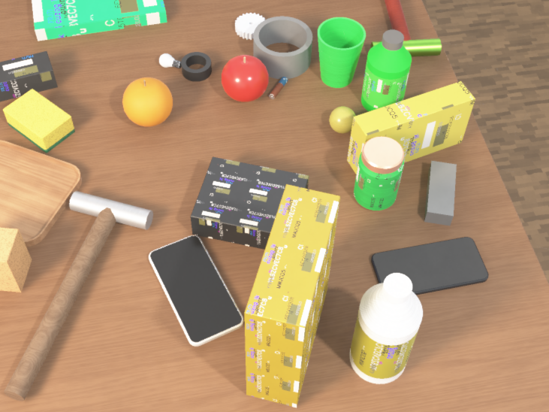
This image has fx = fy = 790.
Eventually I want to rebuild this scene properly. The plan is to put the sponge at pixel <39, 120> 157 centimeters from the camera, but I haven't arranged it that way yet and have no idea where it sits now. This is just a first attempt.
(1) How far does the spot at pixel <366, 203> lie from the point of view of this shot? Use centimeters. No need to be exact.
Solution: 109 centimeters
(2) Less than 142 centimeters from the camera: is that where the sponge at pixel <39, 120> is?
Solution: yep
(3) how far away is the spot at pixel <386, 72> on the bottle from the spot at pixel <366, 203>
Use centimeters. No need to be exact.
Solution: 20 centimeters
